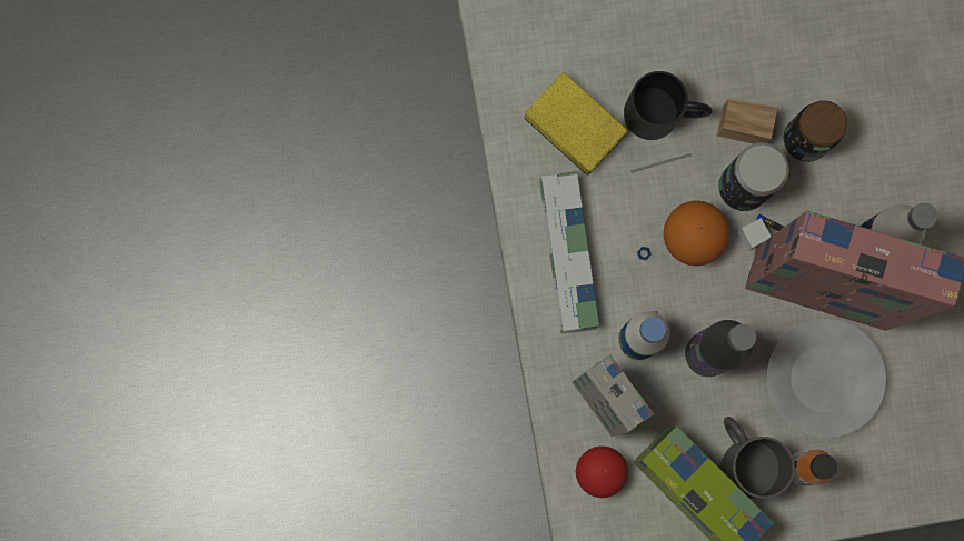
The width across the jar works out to 0.06 m.
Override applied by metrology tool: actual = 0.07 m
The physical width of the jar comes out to 0.07 m.
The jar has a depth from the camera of 2.41 m.
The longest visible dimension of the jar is 0.11 m.
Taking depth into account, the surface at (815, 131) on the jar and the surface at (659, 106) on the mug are 0.25 m apart.
